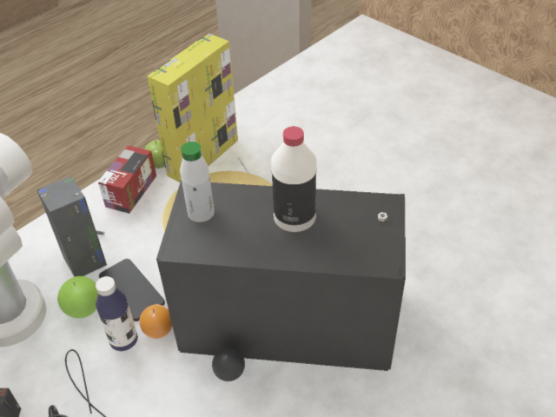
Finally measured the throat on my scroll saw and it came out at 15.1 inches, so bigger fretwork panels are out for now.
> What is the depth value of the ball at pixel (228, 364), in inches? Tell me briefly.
It's about 45.3 inches away.
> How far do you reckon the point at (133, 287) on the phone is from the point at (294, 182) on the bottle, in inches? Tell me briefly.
The distance is about 18.8 inches.
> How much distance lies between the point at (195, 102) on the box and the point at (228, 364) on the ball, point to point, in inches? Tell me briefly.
Around 22.1 inches.
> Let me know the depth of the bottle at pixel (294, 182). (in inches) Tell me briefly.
That's 39.6 inches.
